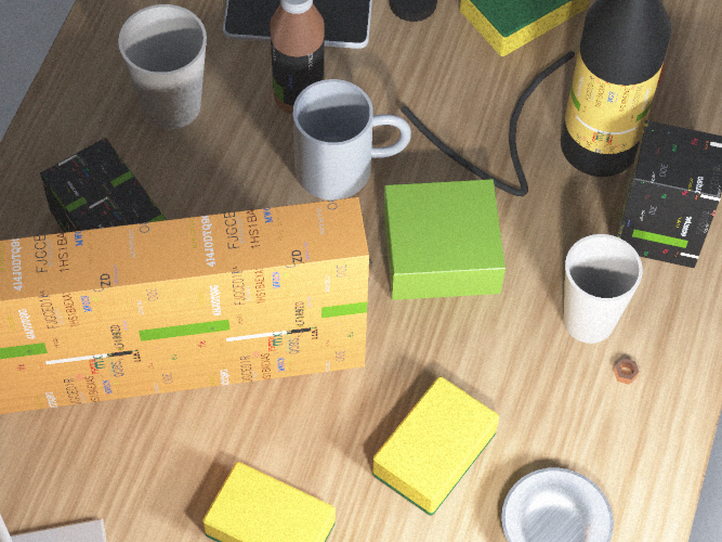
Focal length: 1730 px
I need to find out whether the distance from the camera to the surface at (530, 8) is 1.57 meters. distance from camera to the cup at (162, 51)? 1.67 meters
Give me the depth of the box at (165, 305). 1.4 meters
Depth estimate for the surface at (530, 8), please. 1.71 meters
